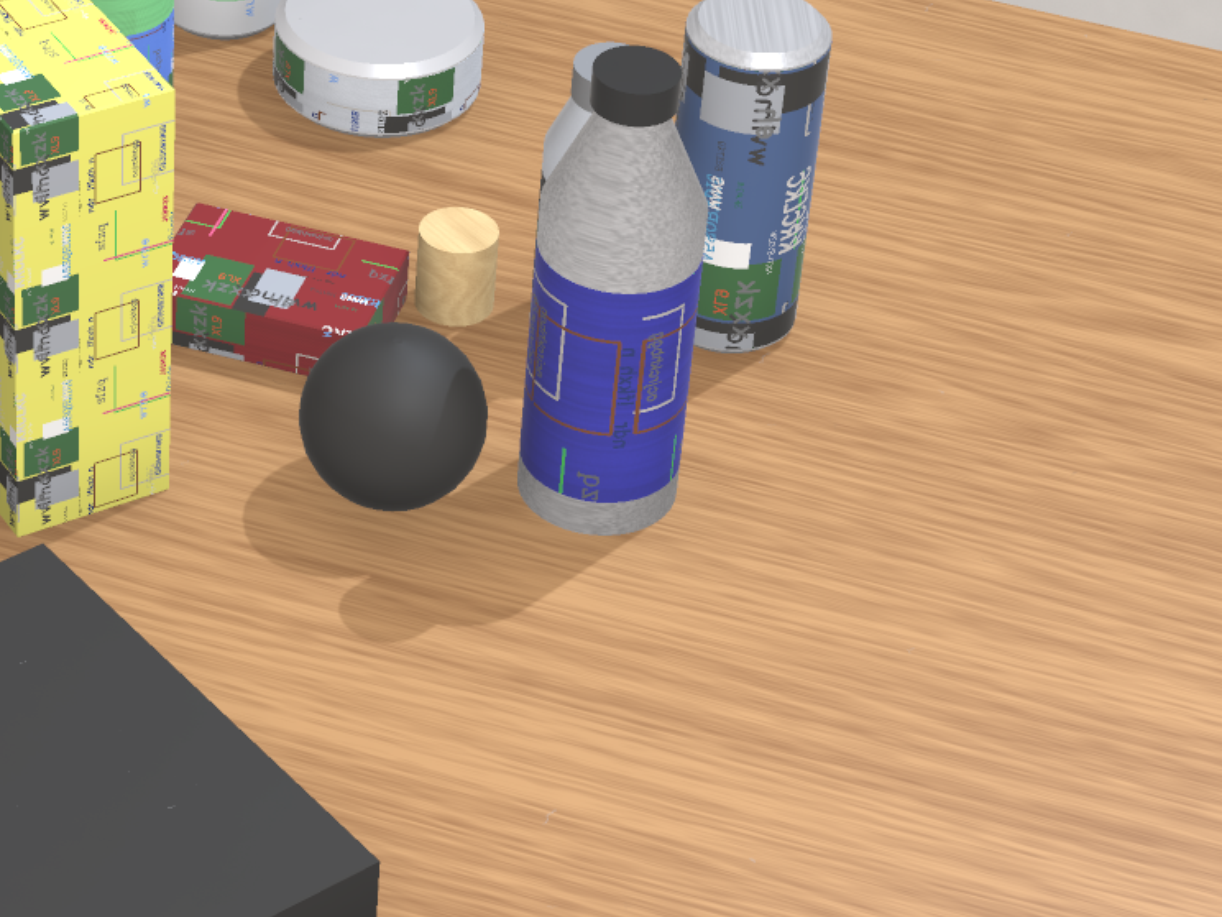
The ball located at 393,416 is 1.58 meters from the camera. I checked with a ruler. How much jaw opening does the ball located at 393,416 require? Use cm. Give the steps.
Depth ≈ 158.0 cm, as given
Opposite edges: (299, 416), (486, 416)
Size in the image = 486 − 299 = 187 px
Focal length ≈ 4060 px
True size = depth × size in the image / focal length = 158.0 × 187 / 4060 = 7.3 cm
